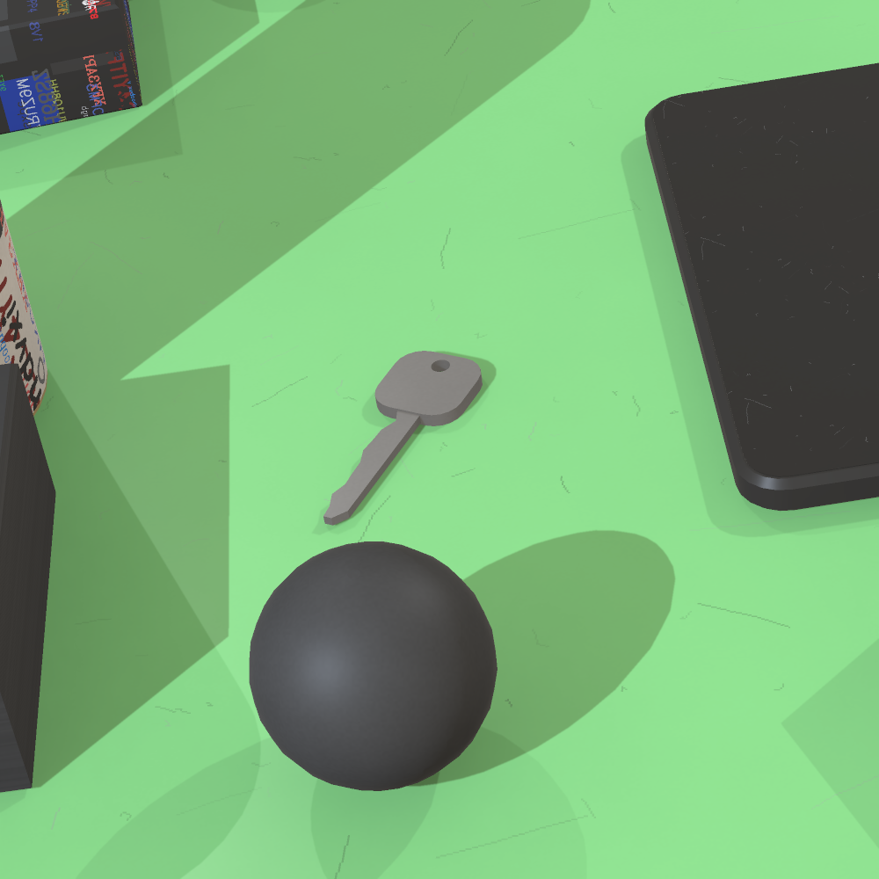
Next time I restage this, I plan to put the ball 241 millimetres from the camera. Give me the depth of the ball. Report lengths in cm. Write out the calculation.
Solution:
Actual size: about 4.2 cm
Edges: (261, 721), (483, 610)
Apparent size = sqrt((483 - 261)^2 + (721 - 610)^2) = 248 px
Focal length: about 2720 px
Depth = focal length * actual size / apparent size = 2720 * 4.2 / 248 = 46.1 cm
